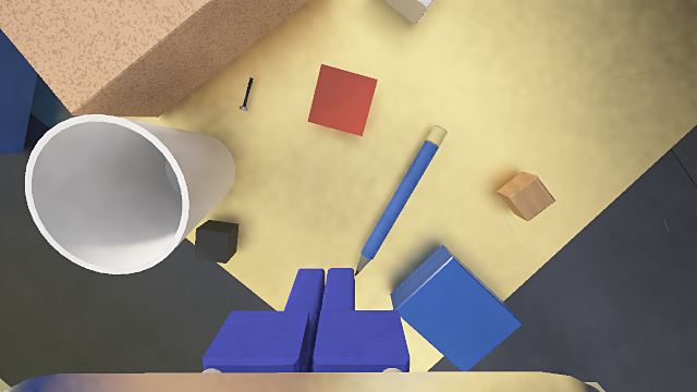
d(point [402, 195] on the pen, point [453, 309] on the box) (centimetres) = 9.1
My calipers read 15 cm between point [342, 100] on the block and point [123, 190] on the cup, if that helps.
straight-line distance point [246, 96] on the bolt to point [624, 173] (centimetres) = 28.9
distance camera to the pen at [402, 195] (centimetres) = 26.3
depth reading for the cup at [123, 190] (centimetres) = 22.5
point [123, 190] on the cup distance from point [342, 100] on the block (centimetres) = 15
